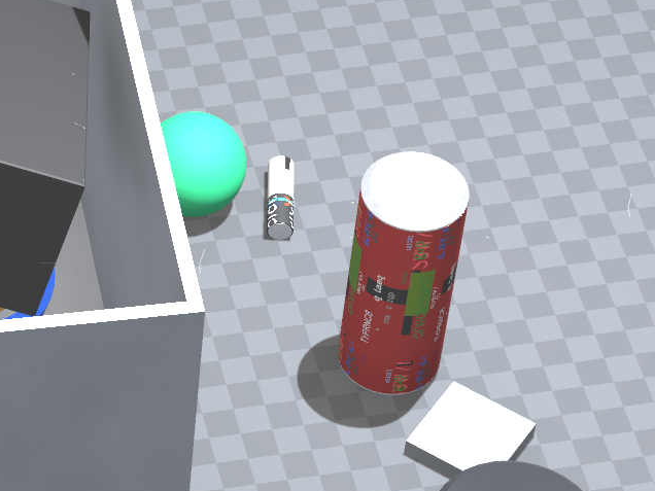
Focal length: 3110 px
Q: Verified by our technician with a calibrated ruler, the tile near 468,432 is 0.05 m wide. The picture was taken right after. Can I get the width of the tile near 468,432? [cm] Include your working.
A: Physical size ≈ 5.0 cm (from the question)
No estimate is needed, so the answer is 5.0 cm.
